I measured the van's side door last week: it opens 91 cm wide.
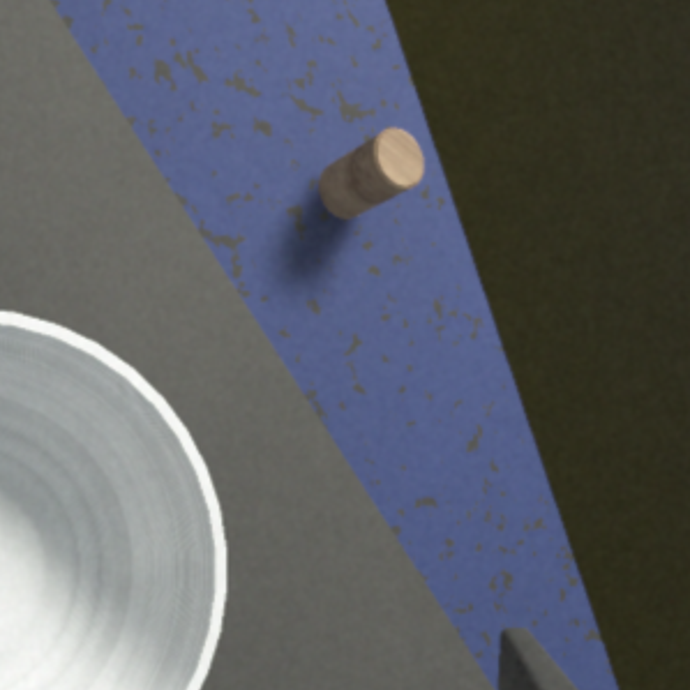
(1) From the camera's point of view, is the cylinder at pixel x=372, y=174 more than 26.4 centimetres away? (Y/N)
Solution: Y
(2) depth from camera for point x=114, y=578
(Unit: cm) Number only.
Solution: 28.1
